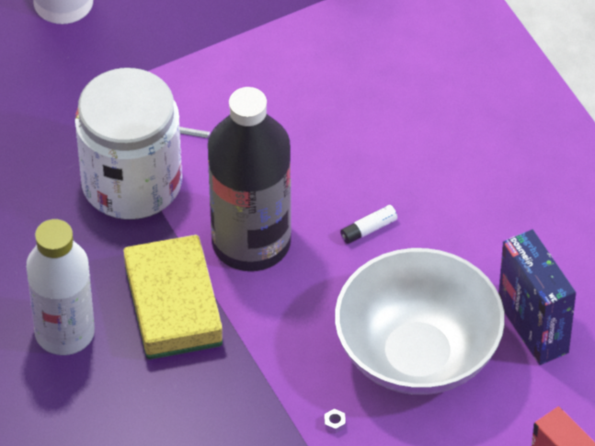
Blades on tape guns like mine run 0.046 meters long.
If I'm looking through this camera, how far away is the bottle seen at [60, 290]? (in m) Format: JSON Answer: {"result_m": 2.56}
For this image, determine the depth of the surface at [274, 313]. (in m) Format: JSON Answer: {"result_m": 2.66}
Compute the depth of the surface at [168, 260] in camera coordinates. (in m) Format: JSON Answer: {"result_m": 2.66}
